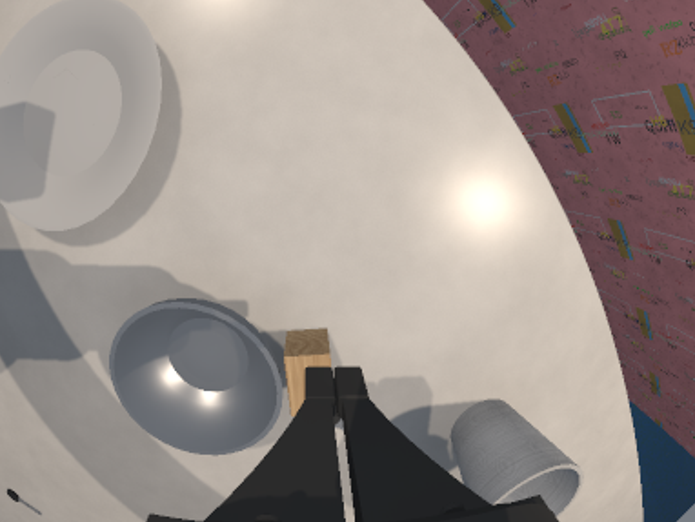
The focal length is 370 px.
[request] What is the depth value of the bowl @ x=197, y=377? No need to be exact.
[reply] approx. 21 cm
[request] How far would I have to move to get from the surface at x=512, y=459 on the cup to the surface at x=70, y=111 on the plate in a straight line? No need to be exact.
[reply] approx. 33 cm
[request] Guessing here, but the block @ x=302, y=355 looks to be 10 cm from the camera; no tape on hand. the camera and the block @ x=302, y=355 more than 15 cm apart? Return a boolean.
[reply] true
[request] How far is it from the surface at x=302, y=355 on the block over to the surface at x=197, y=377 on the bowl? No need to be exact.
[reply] approx. 8 cm
